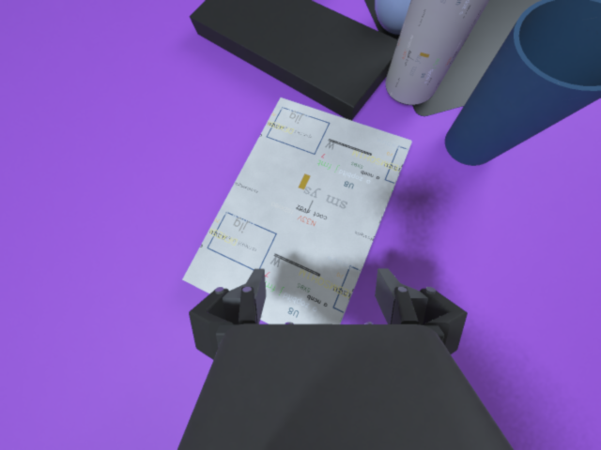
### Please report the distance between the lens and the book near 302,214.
222mm

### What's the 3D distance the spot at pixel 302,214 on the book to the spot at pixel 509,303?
192mm

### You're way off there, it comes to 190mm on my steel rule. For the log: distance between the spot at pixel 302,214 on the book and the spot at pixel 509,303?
190mm

